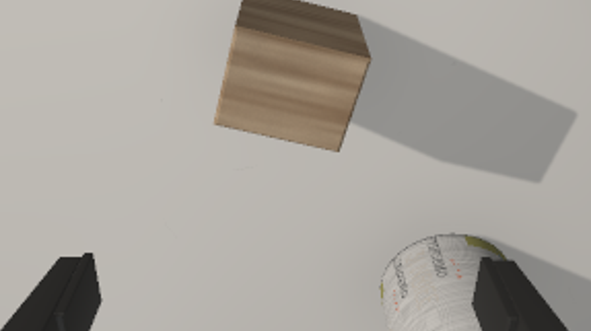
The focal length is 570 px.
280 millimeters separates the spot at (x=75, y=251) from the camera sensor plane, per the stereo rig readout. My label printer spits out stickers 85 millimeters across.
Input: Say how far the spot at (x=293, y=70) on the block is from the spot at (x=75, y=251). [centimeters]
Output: 16.4
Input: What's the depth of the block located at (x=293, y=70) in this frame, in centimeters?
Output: 17.8
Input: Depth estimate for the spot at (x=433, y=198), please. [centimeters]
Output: 26.4
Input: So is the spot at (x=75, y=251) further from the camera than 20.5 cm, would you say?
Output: yes
